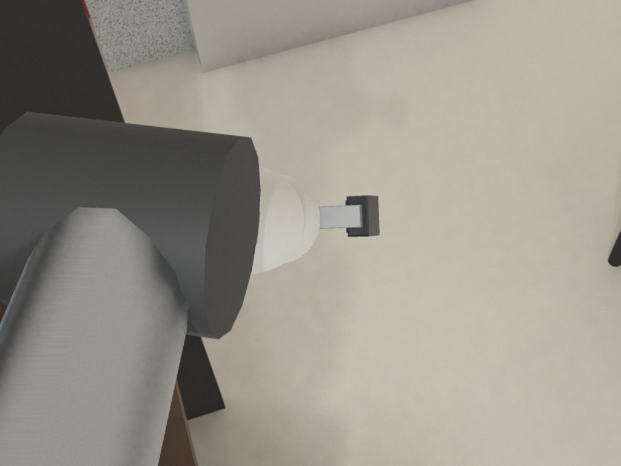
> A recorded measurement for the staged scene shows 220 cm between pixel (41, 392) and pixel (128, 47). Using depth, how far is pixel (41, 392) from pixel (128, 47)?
In the real scene, pixel (41, 392) and pixel (128, 47) are separated by 220 cm, point to point.
